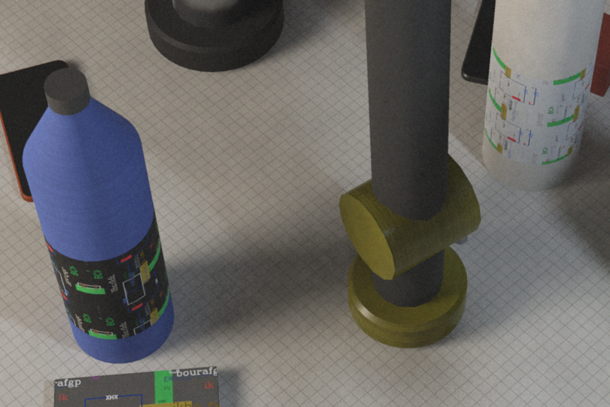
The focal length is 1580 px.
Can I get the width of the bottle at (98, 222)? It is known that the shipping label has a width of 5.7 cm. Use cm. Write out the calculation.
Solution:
Distance ≈ 119.3 cm
Edge pixels: (43, 231), (152, 199)
Apparent size = √((152 - 43)² + (231 - 199)²) = 114 px
True size = distance × apparent size / focal length = 119.3 × 114 / 1580 = 8.6 cm
